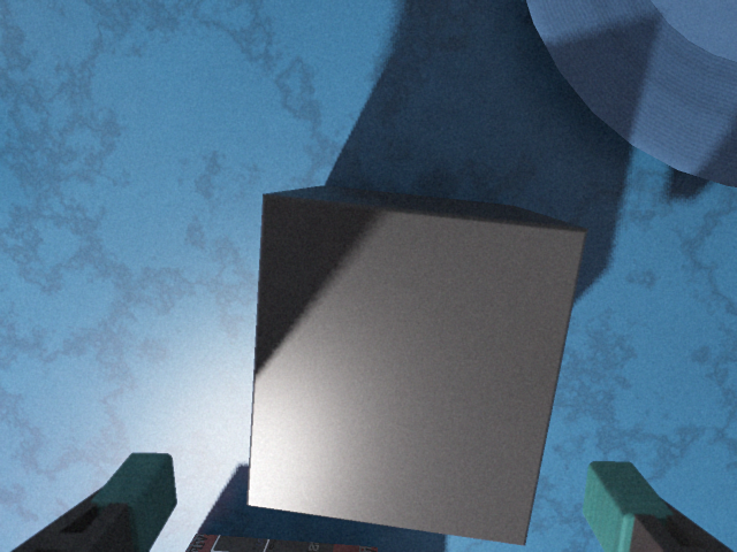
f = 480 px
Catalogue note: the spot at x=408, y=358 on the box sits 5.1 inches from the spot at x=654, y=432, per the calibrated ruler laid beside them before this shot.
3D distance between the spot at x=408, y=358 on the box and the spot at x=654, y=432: 5.1 inches
